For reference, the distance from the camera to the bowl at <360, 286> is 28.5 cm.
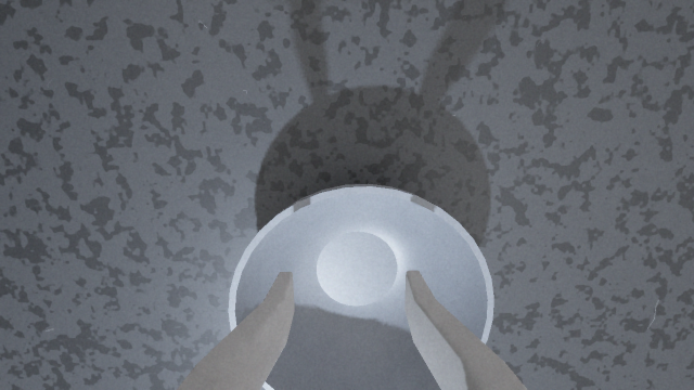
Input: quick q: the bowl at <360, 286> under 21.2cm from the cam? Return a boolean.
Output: False
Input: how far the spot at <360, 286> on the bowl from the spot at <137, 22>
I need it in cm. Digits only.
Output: 23.2
